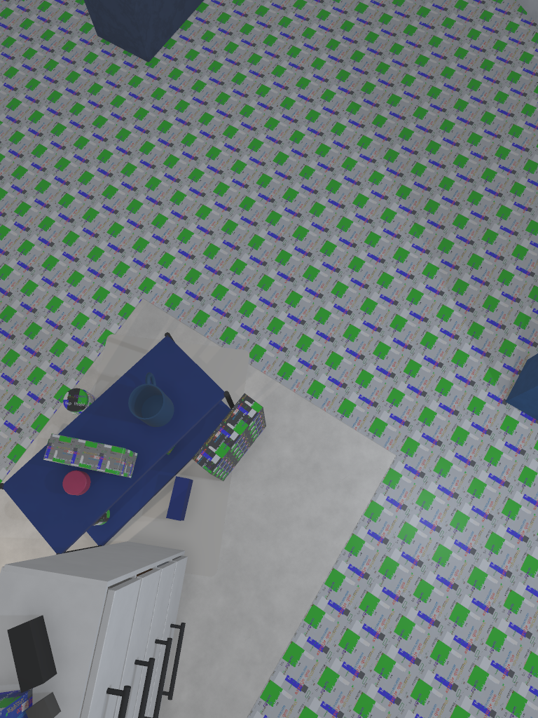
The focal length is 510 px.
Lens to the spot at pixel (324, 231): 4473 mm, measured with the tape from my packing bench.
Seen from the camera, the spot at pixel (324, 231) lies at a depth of 4473 mm.
